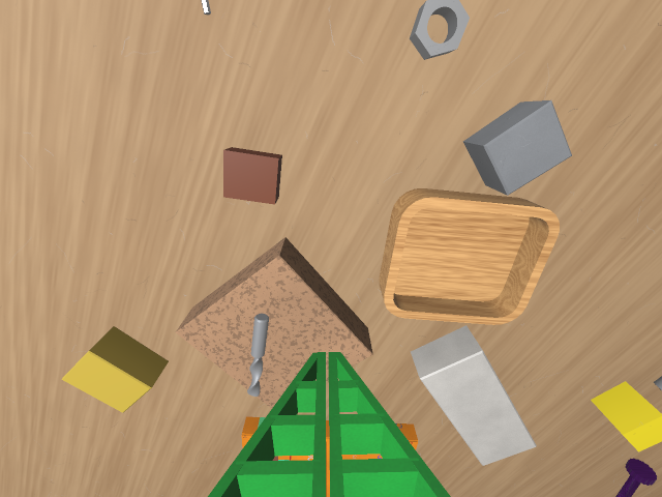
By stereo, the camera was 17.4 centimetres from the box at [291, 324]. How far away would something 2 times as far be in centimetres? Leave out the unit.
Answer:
34.8
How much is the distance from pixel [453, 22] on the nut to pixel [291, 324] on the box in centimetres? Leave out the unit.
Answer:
16.9
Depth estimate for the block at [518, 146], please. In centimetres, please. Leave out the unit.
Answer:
13.6
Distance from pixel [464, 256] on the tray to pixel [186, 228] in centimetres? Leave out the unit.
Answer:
17
